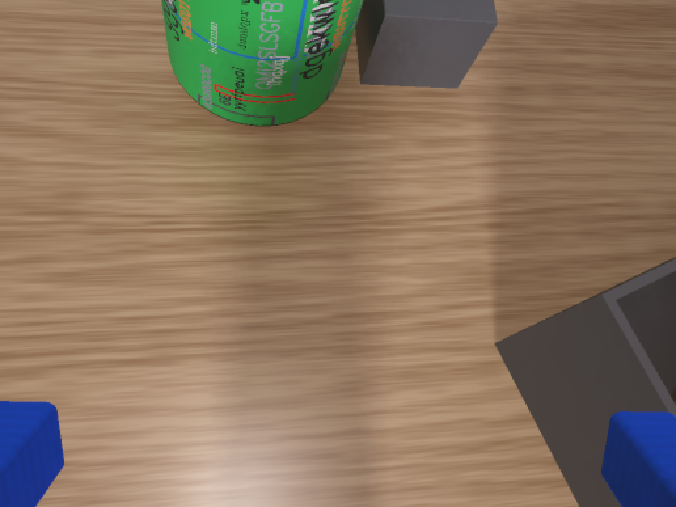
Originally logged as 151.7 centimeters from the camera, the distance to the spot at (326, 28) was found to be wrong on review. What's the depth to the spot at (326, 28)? 21 centimeters
